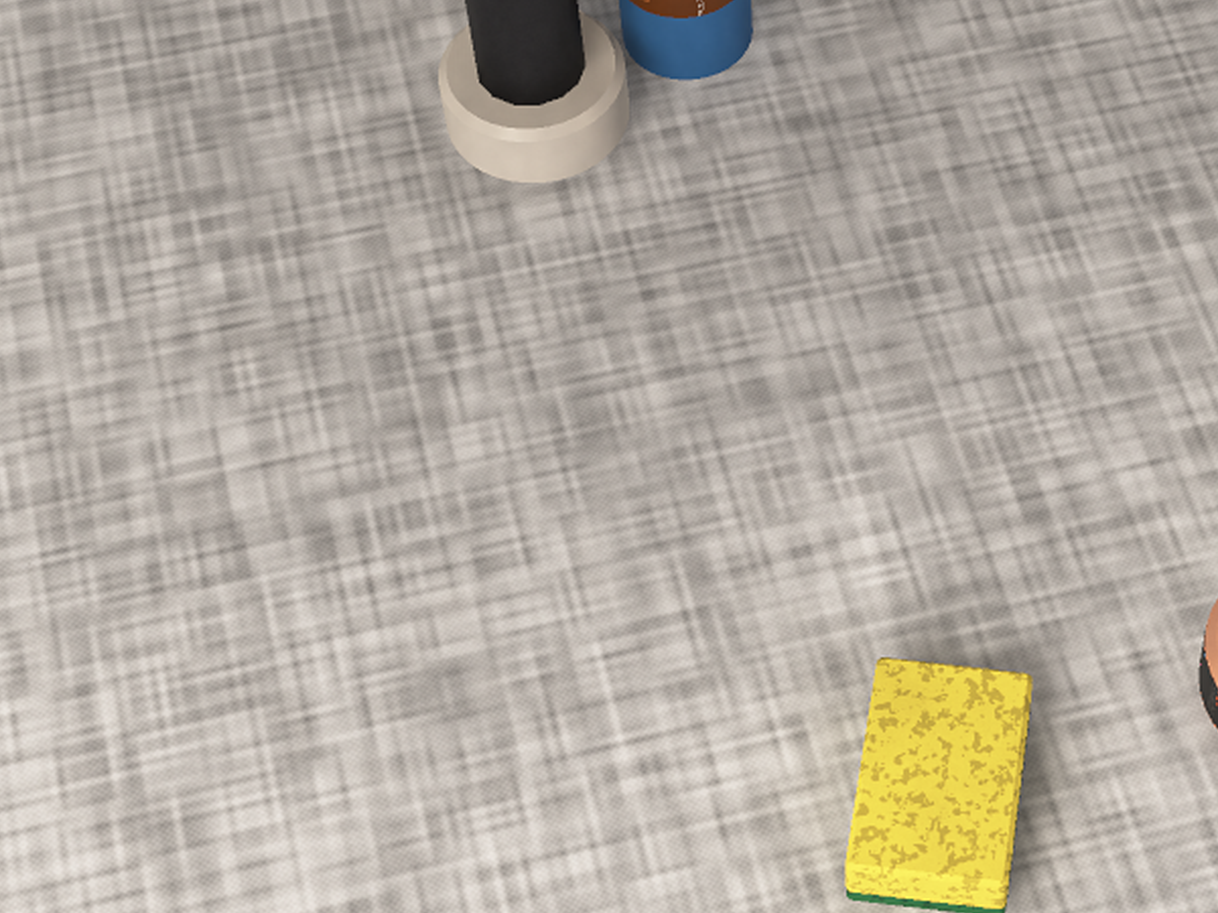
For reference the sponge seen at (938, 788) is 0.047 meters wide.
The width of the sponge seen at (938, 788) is 0.047 meters.
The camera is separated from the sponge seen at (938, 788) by 0.868 meters.
